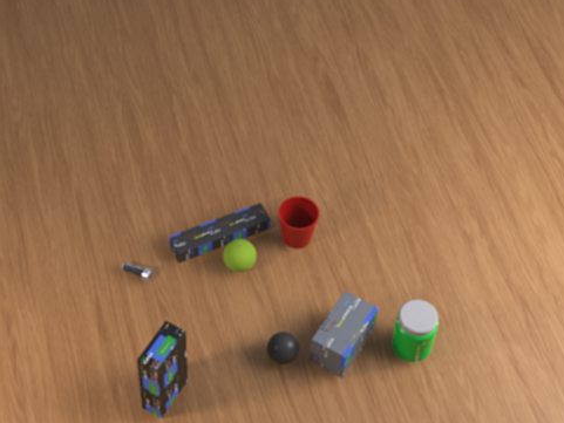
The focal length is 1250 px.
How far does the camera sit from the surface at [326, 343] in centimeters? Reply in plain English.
The surface at [326, 343] is at a depth of 214 centimetres.
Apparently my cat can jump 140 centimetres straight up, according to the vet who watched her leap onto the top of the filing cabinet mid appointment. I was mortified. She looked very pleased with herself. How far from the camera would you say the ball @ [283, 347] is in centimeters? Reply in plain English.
The z-distance from the camera to the ball @ [283, 347] is 215 centimetres.
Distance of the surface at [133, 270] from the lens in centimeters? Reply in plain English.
The camera is separated from the surface at [133, 270] by 228 centimetres.
